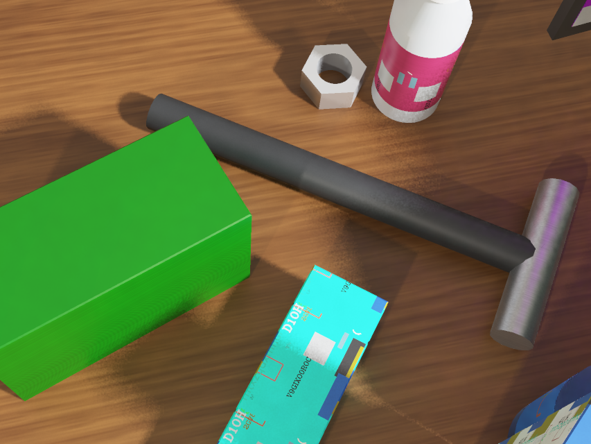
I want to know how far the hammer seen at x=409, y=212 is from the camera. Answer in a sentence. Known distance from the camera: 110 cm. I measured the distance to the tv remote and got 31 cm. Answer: That's given as 110 cm.
